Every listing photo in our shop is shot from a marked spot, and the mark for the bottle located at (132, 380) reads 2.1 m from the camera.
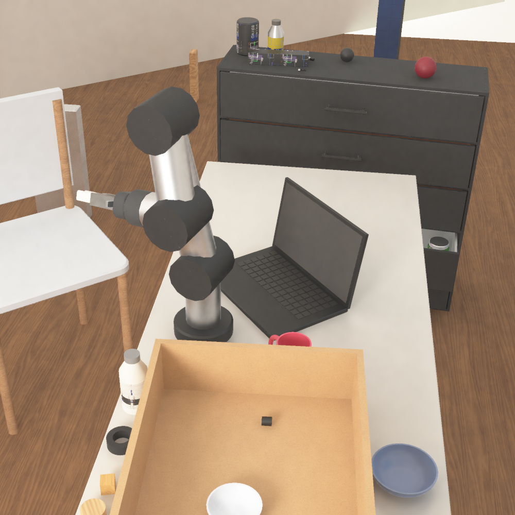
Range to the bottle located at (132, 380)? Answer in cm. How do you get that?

Distance from the camera = 210.0 cm (from the question)
Answer: 210.0 cm
